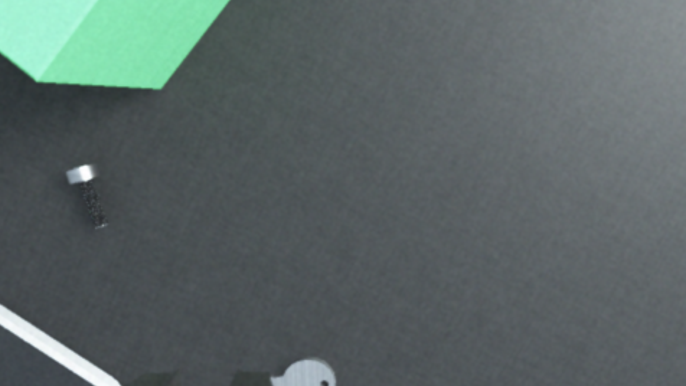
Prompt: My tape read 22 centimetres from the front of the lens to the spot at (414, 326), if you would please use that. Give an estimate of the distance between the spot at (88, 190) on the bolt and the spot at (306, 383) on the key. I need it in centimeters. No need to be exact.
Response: A straight line from the spot at (88, 190) on the bolt to the spot at (306, 383) on the key would be 12 centimetres long.

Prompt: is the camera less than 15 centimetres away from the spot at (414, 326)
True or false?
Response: false

